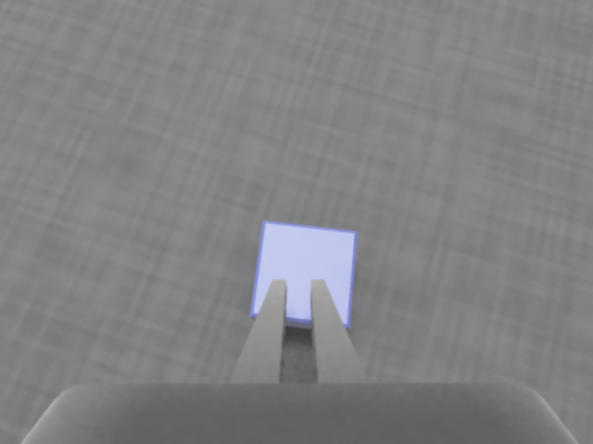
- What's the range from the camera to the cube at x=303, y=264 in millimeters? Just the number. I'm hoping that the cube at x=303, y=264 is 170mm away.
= 189
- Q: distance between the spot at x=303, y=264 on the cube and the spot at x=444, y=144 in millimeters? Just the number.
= 106
